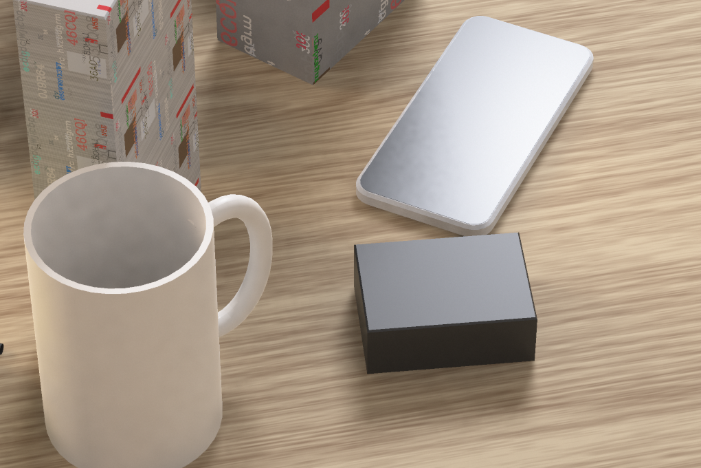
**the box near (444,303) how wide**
Around 0.077m

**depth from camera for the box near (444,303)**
Around 1.267m

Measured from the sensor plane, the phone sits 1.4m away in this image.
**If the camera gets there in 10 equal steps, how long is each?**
0.14m

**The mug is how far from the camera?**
Around 1.189m

